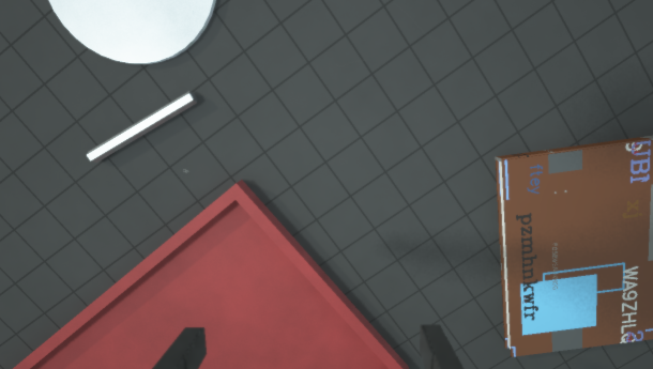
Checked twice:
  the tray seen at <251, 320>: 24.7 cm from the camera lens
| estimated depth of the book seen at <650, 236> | 21.4 cm |
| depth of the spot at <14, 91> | 22.2 cm |
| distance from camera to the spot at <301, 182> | 22.7 cm |
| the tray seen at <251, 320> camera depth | 24.7 cm |
